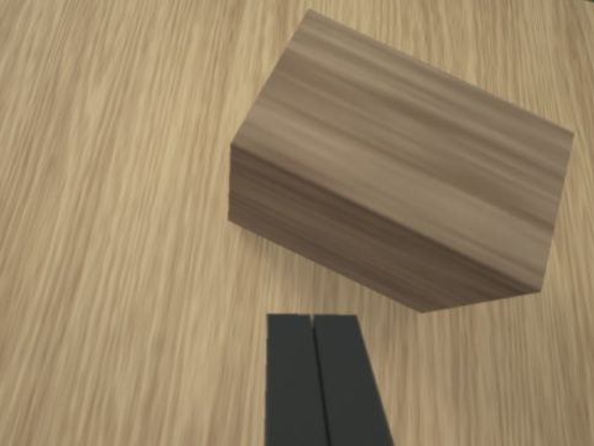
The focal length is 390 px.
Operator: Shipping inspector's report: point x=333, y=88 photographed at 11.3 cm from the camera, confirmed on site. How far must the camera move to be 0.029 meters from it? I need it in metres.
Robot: 0.084 meters
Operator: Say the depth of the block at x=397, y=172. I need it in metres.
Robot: about 0.108 meters
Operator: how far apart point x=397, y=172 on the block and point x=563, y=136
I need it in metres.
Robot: about 0.056 meters
